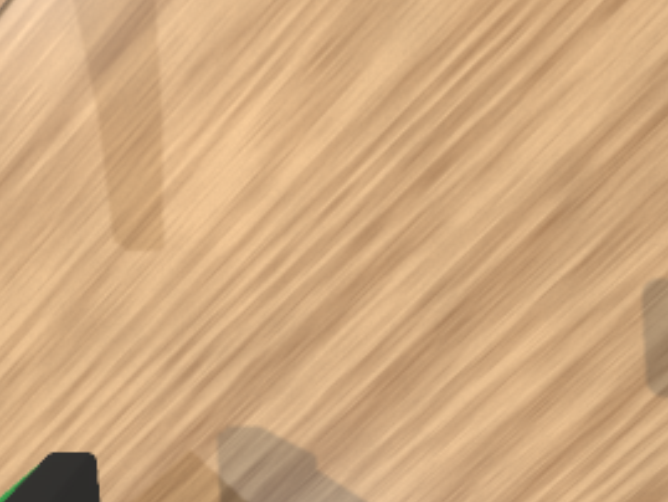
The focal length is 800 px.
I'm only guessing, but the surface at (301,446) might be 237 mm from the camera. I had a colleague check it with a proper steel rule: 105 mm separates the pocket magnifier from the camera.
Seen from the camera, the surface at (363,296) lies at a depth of 169 mm.
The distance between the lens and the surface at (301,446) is 175 mm.
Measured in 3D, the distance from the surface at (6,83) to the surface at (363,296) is 82 mm.
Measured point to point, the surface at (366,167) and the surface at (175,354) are 57 mm apart.
